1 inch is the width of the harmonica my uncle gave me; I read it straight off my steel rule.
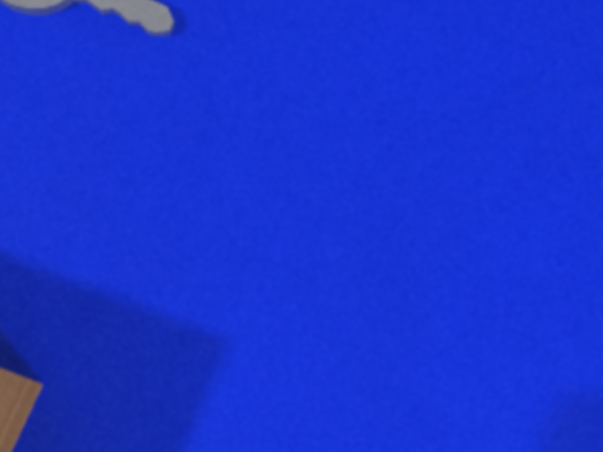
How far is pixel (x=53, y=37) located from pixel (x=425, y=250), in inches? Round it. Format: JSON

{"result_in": 4}

